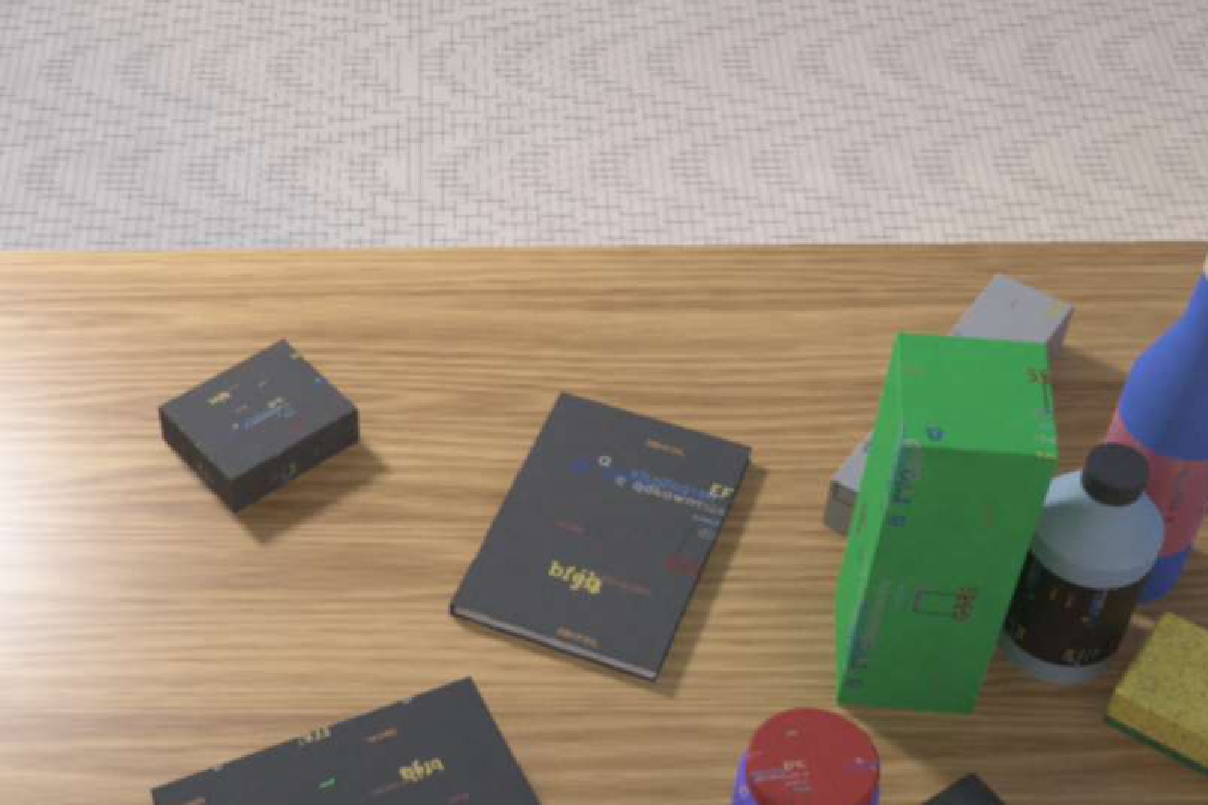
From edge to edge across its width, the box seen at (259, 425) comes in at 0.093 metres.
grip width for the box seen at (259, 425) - 0.093 metres
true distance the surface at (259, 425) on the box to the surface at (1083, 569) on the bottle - 0.442 metres
